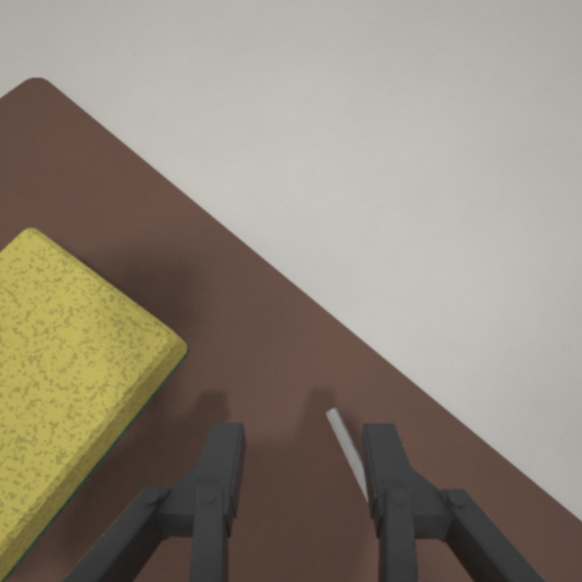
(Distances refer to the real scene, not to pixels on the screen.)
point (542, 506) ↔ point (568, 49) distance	271 millimetres
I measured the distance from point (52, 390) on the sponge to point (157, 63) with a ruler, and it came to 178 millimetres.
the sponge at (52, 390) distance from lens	135 millimetres
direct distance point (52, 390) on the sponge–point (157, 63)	178 millimetres
